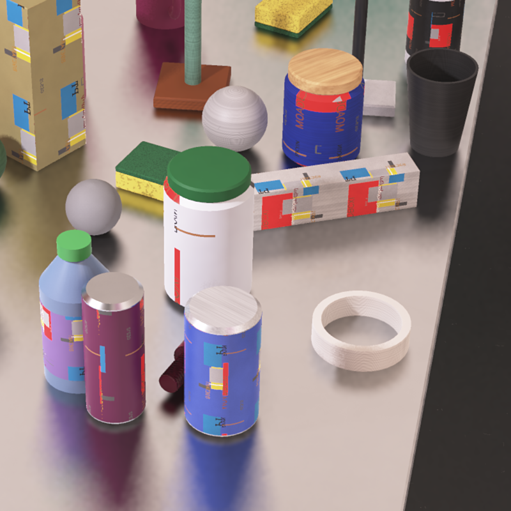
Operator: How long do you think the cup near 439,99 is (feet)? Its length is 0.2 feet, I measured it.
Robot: According to the information above, 0.2 feet.
